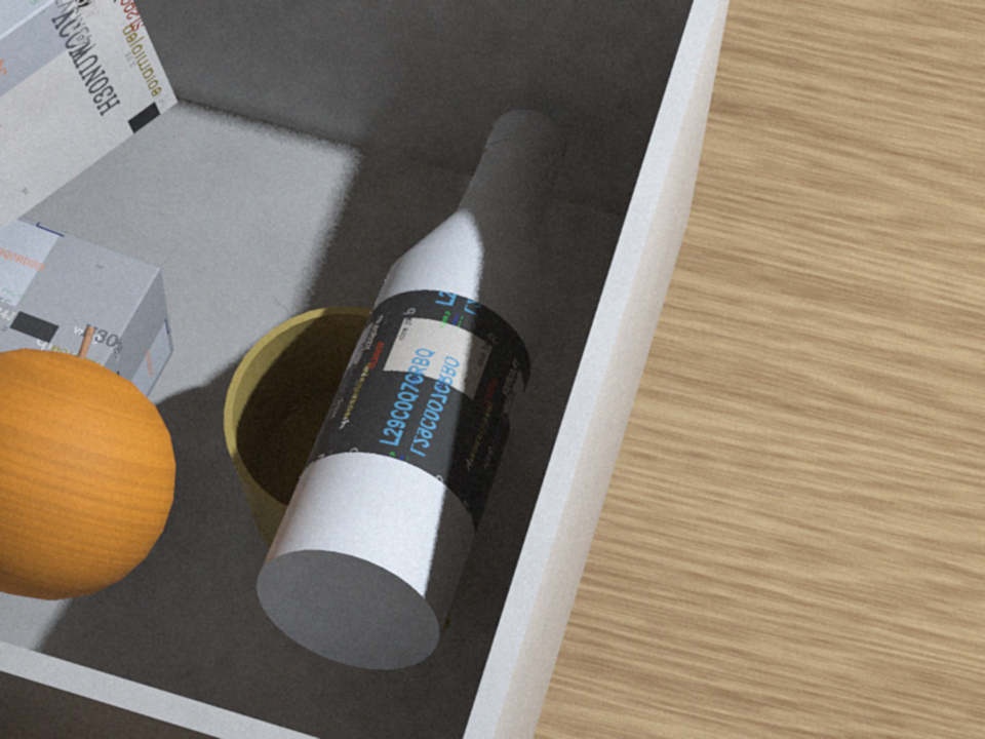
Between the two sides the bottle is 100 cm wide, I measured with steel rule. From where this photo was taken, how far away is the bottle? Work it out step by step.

100 cm can't be right, so I'll go by the picture.
Physical span ~ 5.8 cm
Opposite edges: (354, 352), (514, 420)
Apparent span = sqrt((514 - 354)**2 + (420 - 352)**2) = 174 px
Focal length ~ 2060 px
Distance = focal length * physical span / apparent span = 2060 * 5.8 / 174 = 68.7 cm
